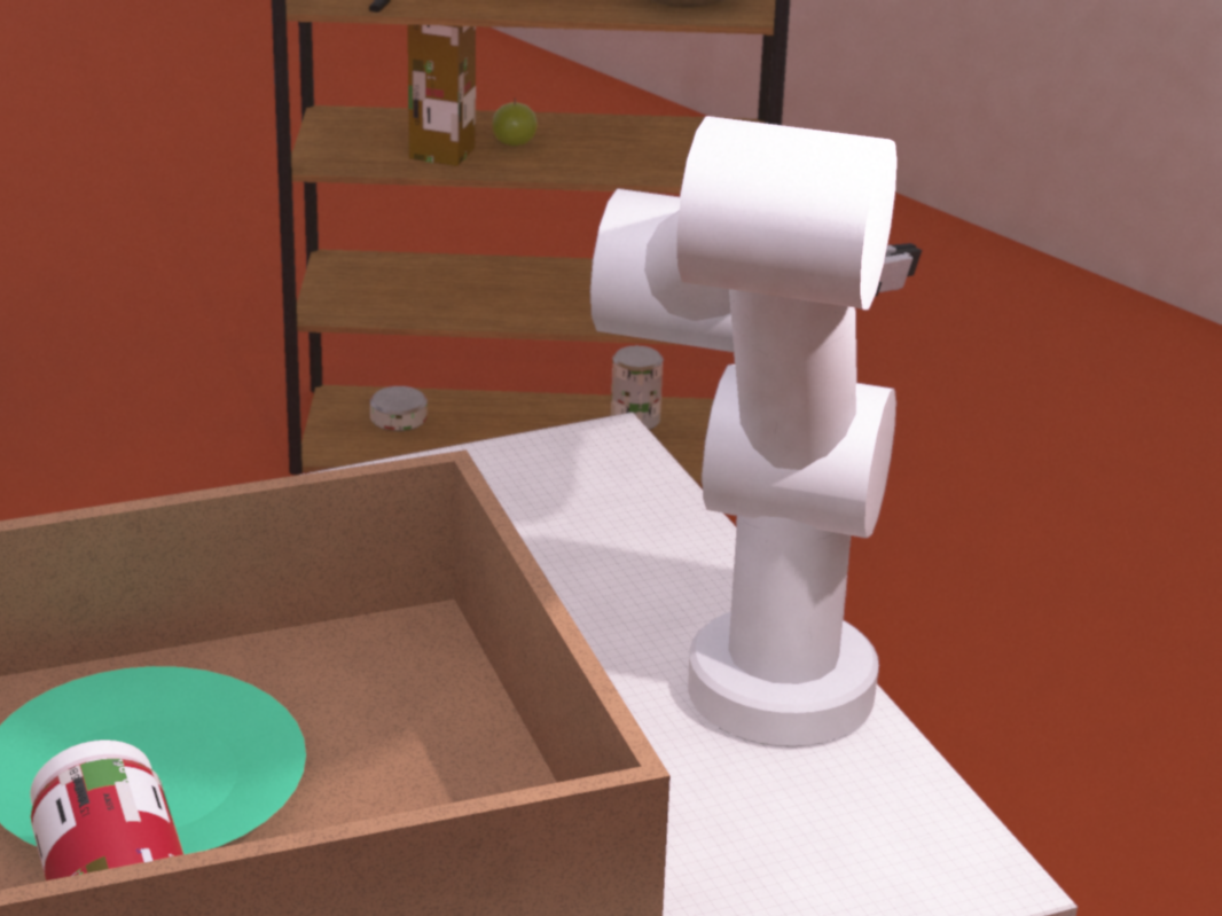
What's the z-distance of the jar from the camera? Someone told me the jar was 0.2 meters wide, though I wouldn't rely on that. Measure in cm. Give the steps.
Actual size ≈ 8.0 cm
Endpoints: (31, 819), (164, 792)
Apparent size = sqrt((164 - 31)^2 + (819 - 792)^2) = 136 px
Focal length ≈ 2530 px
Distance = focal length * actual size / apparent size = 2530 * 8.0 / 136 = 148.8 cm
